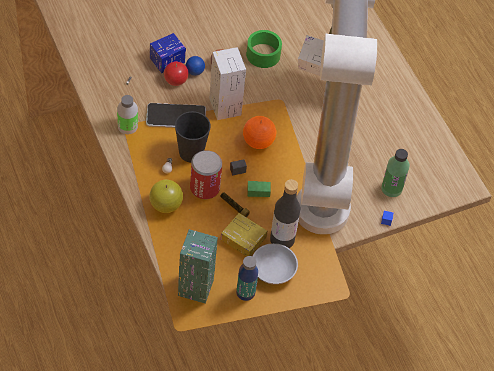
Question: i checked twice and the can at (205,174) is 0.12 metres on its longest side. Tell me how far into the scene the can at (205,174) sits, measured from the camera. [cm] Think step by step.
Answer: True size = 12.0 cm (as stated)
Edge pixels: (203, 199), (207, 150)
Size in pixels = √((207 - 203)² + (199 - 150)²) = 49 px
Focal length ≈ 1270 px
Distance from the camera = focal length · true size / size in pixels = 1270 · 12.0 / 49 = 311.0 cm
